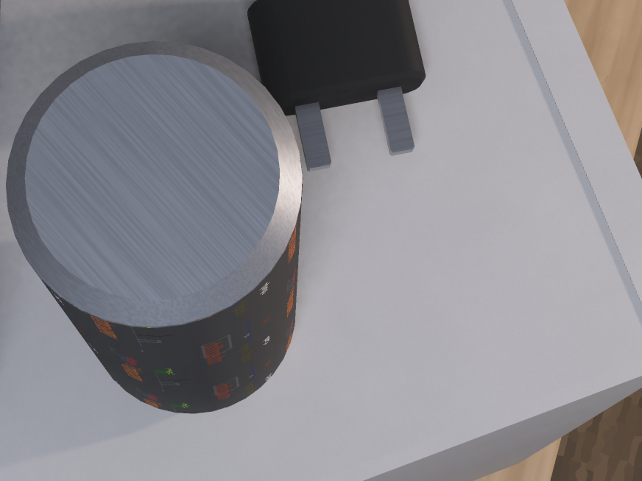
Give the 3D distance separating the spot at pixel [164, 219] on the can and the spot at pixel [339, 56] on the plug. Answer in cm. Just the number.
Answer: 14.3
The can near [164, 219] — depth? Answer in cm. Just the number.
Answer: 27.7
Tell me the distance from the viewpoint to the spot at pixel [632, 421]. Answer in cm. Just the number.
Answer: 157.1
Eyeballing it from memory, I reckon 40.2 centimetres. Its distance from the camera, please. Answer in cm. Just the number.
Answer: 157.1
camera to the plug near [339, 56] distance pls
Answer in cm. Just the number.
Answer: 40.9
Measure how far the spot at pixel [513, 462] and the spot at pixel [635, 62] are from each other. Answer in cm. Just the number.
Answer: 20.8
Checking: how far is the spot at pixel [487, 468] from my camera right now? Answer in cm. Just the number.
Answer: 62.3
